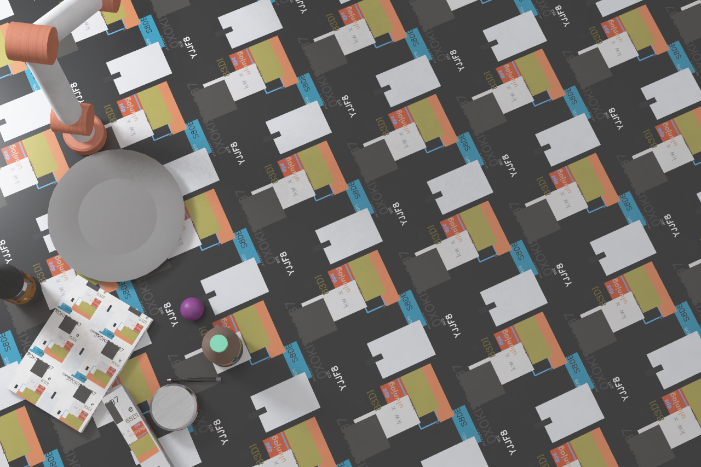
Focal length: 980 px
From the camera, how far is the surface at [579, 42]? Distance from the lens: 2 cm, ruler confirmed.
Roughly 1.97 m. The 2 cm figure must have the wrong number or unit.
